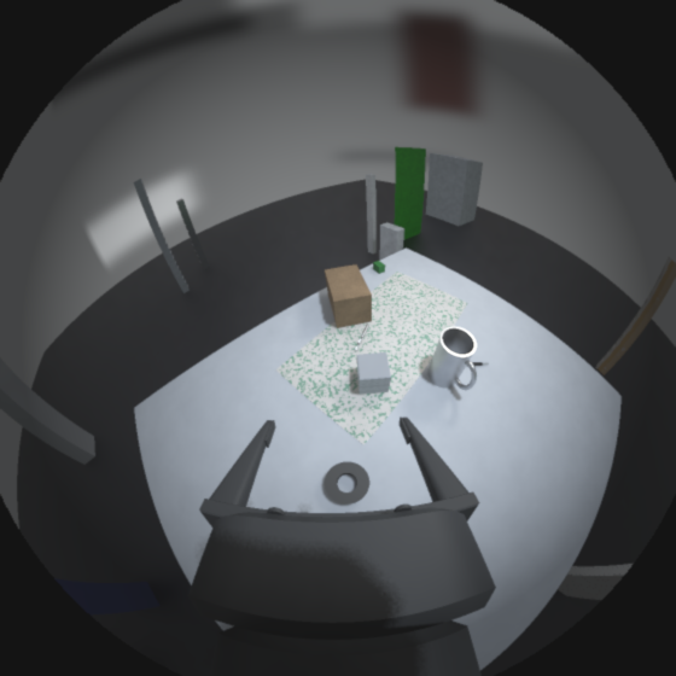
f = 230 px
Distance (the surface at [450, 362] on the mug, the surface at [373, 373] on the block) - 0.14 meters.
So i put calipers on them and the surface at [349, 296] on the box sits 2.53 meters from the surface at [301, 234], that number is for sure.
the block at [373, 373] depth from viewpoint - 0.39 meters.
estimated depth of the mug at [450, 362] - 0.36 meters.
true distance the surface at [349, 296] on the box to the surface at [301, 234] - 2.53 meters.
